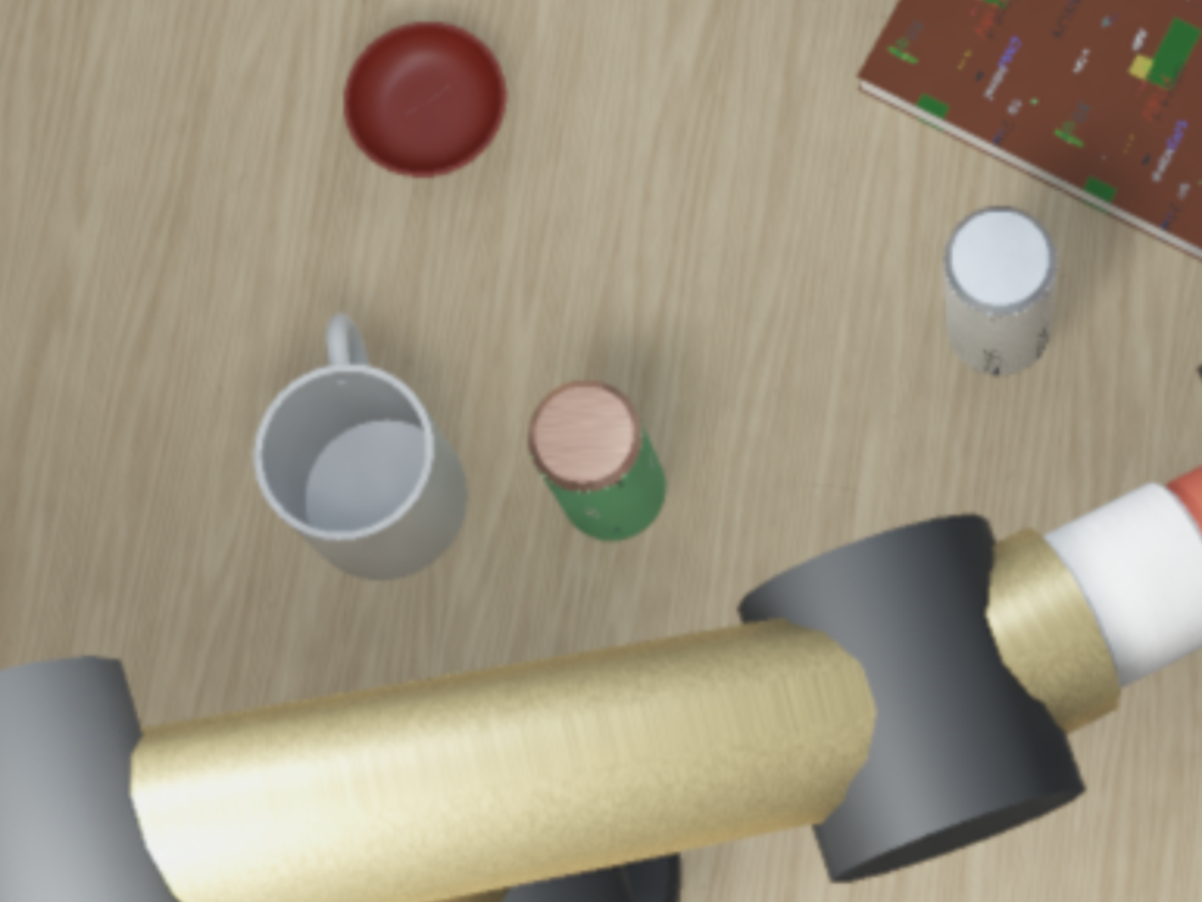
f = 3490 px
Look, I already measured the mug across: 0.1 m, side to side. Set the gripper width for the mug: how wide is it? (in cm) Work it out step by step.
Physical size ≈ 10.0 cm (given)
Answer: 10.0 cm
